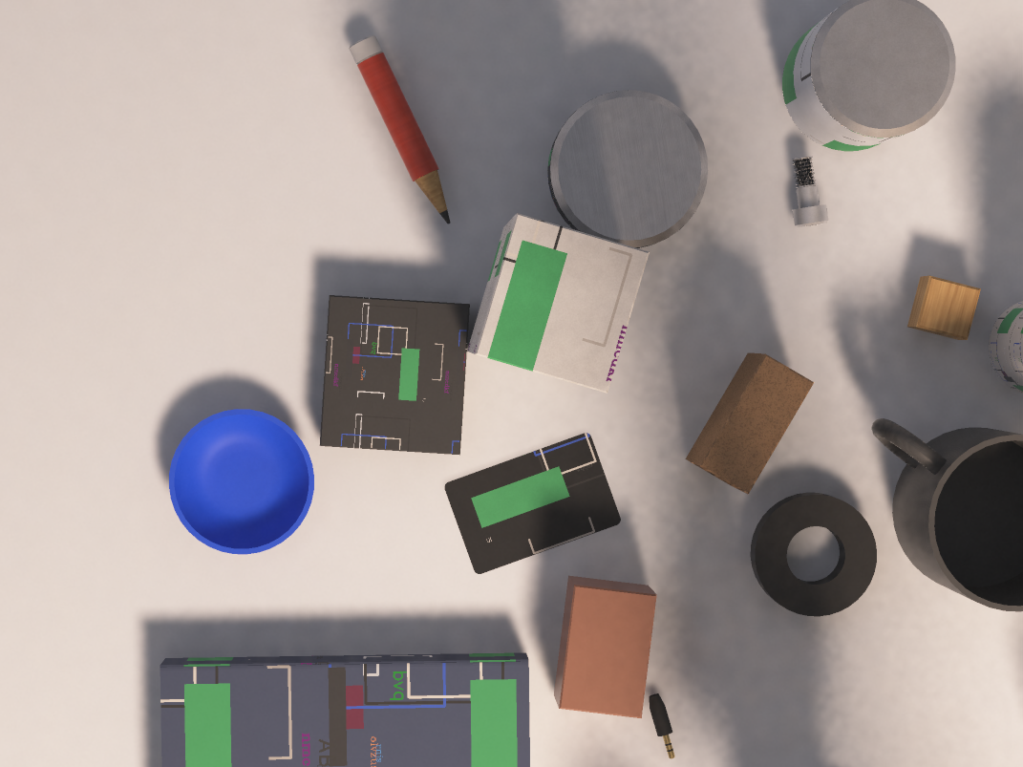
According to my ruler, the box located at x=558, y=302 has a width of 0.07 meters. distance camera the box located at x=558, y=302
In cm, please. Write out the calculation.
True span ≈ 7.0 cm (as stated)
Edges: (488, 281), (627, 322)
Span in the image = √((627 − 488)² + (322 − 281)²) = 145 px
Focal length ≈ 2600 px
Depth = focal length × true span / span in the image = 2600 × 7.0 / 145 = 125.5 cm
